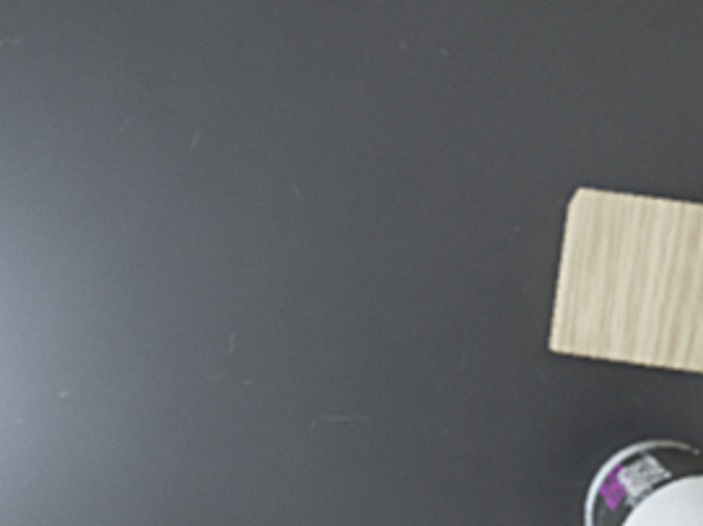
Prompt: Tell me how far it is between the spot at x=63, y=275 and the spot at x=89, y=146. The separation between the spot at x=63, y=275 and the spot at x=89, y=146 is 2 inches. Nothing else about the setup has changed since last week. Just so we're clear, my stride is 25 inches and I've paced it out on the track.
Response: The distance from the spot at x=63, y=275 to the spot at x=89, y=146 is 2 inches.

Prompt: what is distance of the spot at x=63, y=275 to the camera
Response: The spot at x=63, y=275 is at a depth of 17.8 inches.

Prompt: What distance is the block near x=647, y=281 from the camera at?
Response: The block near x=647, y=281 is at a depth of 14.5 inches.

